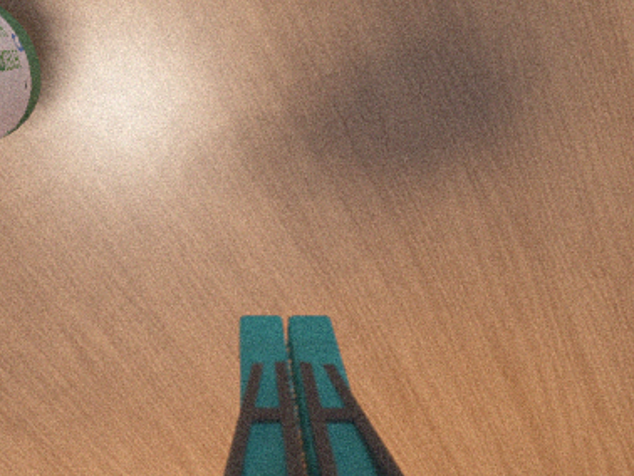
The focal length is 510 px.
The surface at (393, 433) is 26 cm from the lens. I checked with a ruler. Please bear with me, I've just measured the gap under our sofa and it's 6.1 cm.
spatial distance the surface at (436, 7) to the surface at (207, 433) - 20 cm
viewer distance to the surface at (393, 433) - 26 cm
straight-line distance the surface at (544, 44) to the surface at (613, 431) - 20 cm
